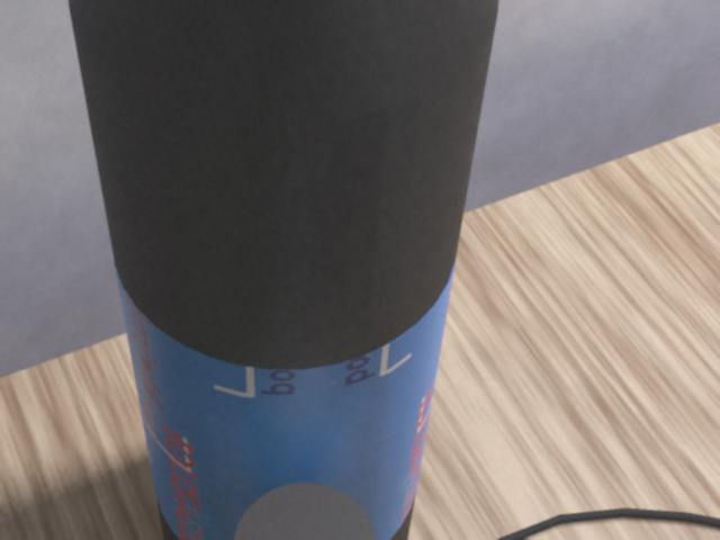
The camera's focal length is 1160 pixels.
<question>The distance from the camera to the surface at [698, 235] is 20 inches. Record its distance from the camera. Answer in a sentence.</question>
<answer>Along the camera's viewing axis, the surface at [698, 235] is 20 inches out.</answer>
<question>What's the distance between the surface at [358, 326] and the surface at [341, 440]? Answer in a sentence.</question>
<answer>From the surface at [358, 326] to the surface at [341, 440] it is 2 inches.</answer>
